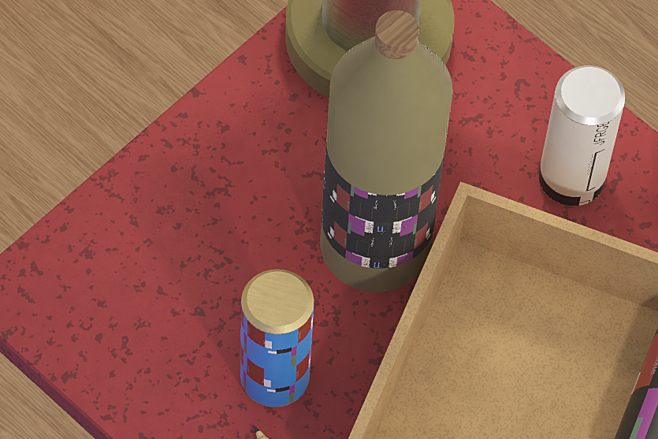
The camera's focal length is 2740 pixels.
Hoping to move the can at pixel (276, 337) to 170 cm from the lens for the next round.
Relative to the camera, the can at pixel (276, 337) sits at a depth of 199 cm.
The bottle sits 196 cm from the camera.
